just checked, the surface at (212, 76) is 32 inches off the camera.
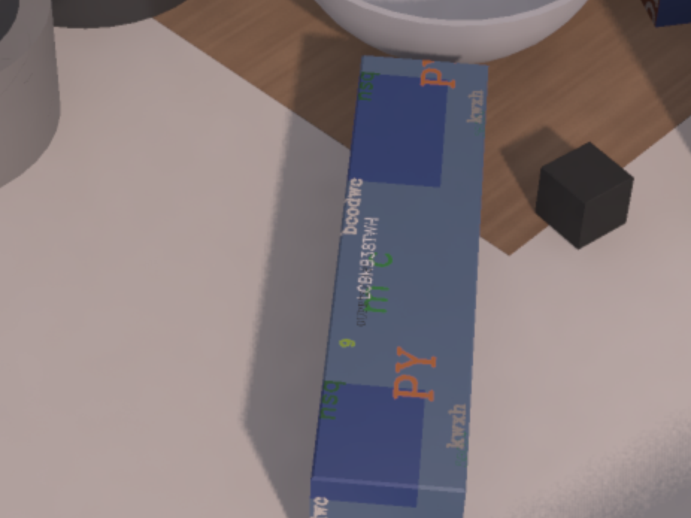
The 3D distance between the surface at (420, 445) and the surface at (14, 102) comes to 9 inches.
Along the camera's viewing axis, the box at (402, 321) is 26 inches out.
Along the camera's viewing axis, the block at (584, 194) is 29 inches out.
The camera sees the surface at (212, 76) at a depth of 32 inches.
